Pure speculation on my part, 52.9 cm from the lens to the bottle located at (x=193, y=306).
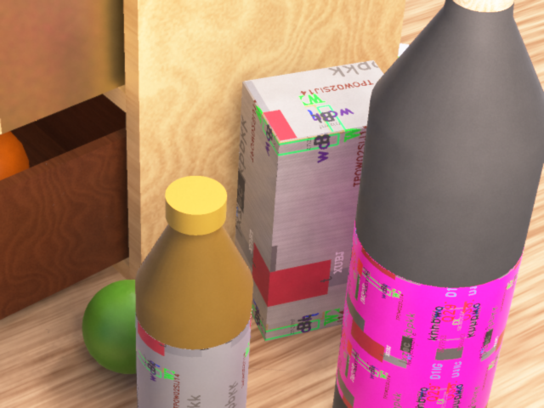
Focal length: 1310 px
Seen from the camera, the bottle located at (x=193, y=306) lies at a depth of 64.9 cm.
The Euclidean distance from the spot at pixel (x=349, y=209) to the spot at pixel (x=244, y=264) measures 12.7 cm.
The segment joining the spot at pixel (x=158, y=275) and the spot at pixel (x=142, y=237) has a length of 17.4 cm.
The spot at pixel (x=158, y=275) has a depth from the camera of 65.2 cm.
